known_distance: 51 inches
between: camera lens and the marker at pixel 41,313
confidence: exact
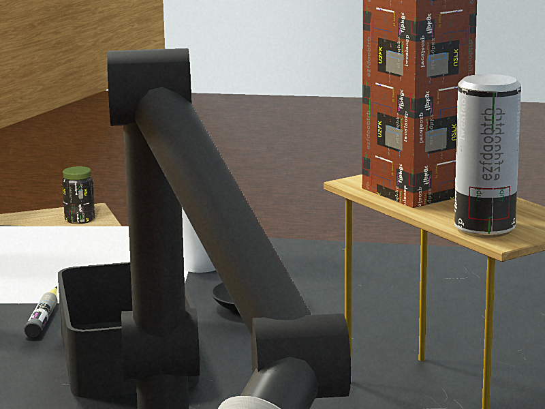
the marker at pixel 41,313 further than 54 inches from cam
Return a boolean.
False
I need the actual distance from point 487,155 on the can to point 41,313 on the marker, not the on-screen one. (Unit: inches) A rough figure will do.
About 20 inches.
